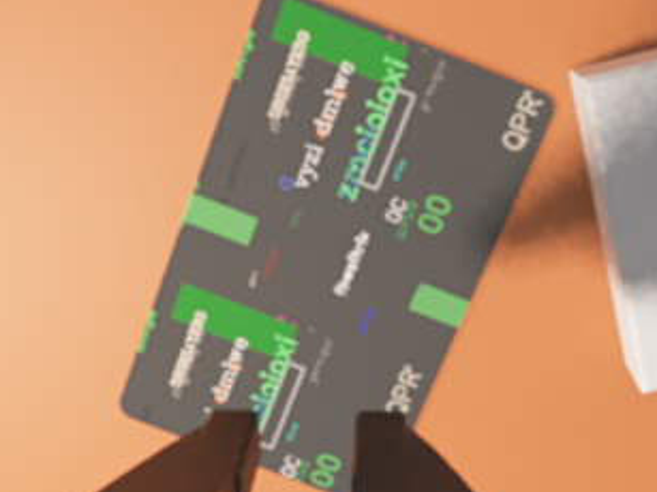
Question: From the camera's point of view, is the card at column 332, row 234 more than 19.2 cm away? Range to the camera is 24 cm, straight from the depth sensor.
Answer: Yep.

